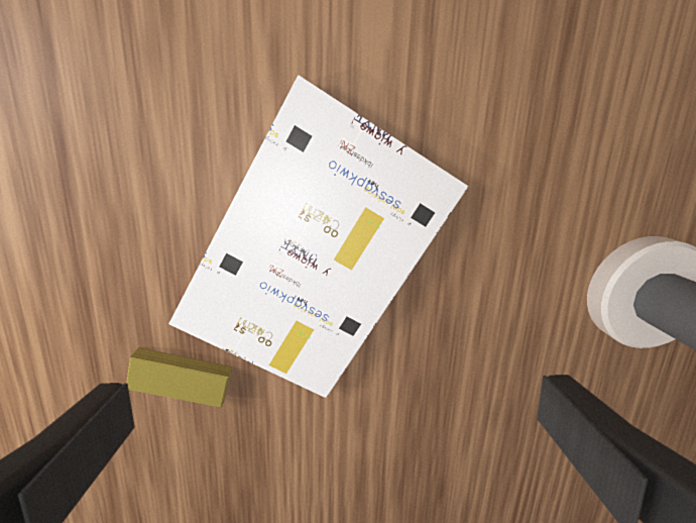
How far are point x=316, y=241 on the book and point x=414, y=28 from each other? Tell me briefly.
Close to 6.1 inches.

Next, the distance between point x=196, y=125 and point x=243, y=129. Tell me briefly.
Looks like 1.2 inches.

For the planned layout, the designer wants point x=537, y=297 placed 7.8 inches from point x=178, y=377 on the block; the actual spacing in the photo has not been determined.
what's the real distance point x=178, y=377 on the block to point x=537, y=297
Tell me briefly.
roughly 11.5 inches

